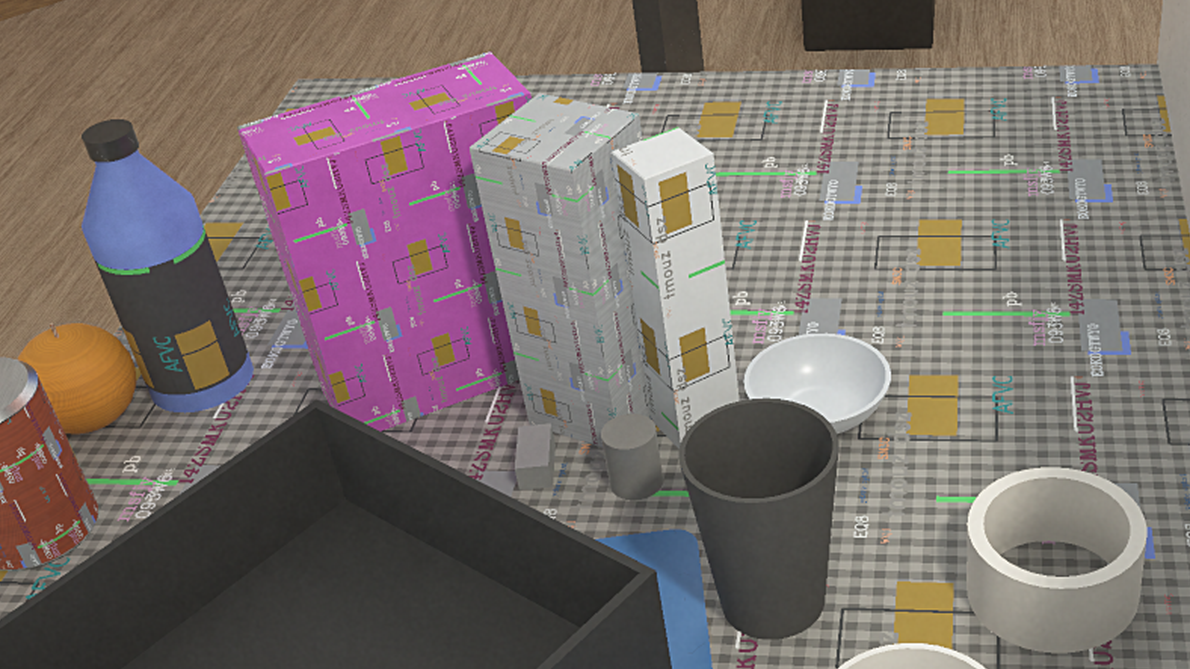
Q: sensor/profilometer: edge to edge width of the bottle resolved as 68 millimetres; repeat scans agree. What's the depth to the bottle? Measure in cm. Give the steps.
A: Real size ≈ 6.8 cm (as stated)
Edge pixels: (106, 285), (209, 243)
Size in the image = √((209 - 106)² + (285 - 243)²) = 111 px
Focal length ≈ 1550 px
Distance = focal length · real size / size in the image = 1550 · 6.8 / 111 = 95.0 cm
